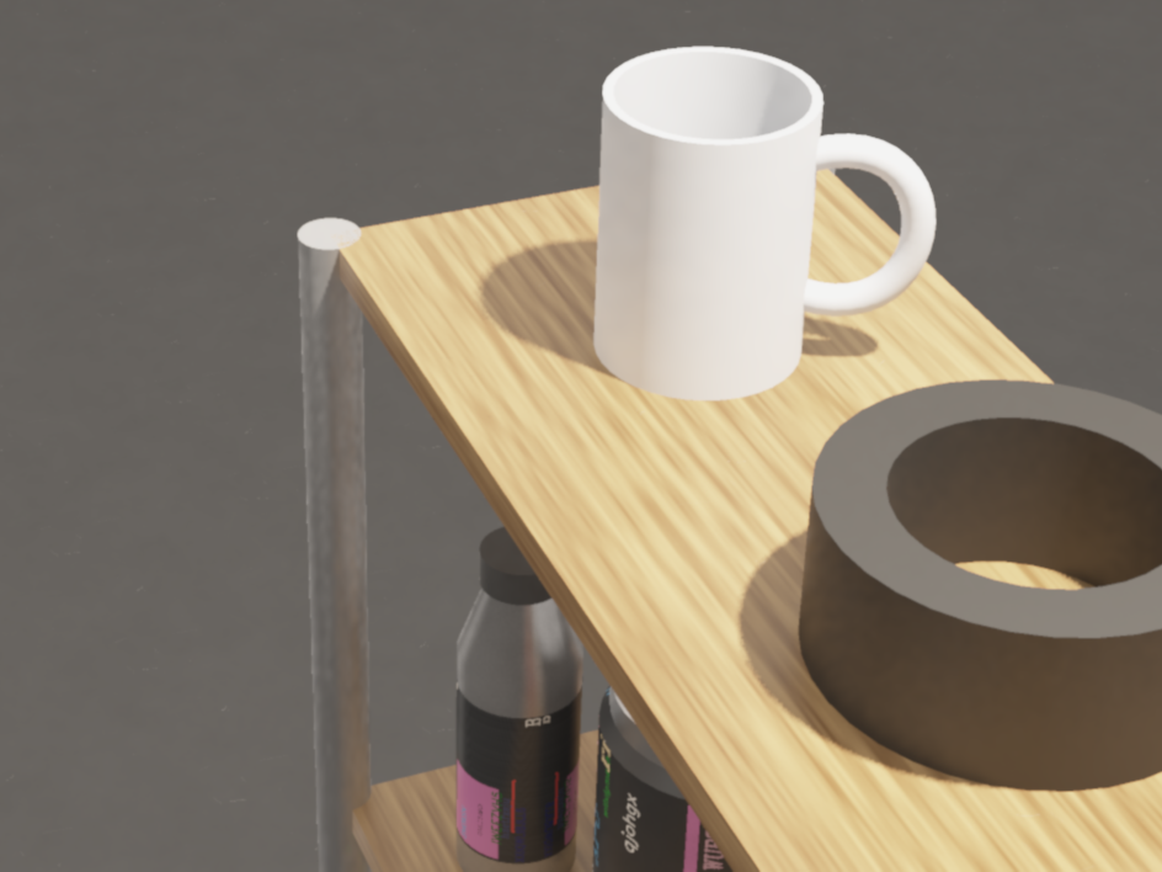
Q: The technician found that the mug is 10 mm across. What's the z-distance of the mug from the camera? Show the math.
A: 10 mm can't be right, so I'll go by the picture.
True size: about 10.1 cm
Edge pixels: (598, 219), (934, 232)
Apparent size = sqrt((934 - 598)^2 + (232 - 219)^2) = 336 px
Focal length: about 2580 px
Distance = focal length * true size / apparent size = 2580 * 10.1 / 336 = 77.6 cm
